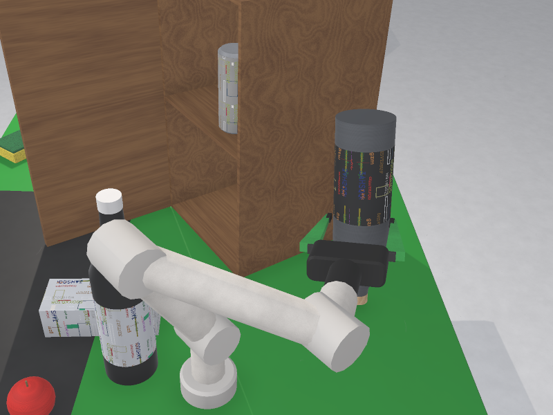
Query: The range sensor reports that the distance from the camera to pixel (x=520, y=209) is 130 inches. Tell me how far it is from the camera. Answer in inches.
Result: 130 inches
